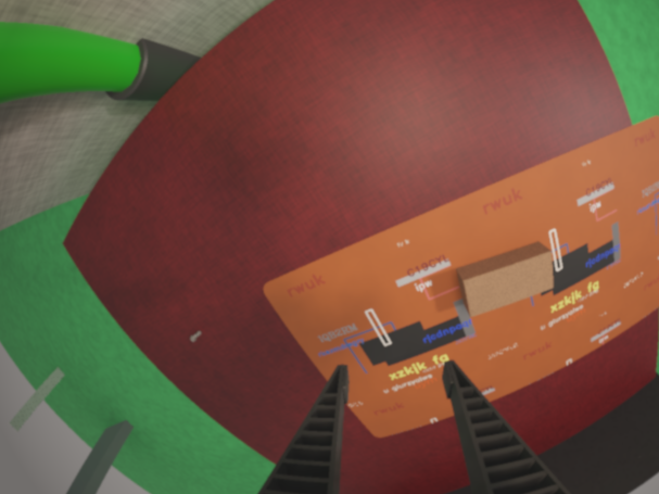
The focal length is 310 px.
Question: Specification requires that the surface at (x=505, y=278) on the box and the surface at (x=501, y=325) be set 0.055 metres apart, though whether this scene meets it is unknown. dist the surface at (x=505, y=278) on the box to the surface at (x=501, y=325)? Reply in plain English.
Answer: From the surface at (x=505, y=278) on the box to the surface at (x=501, y=325) it is 0.104 metres.

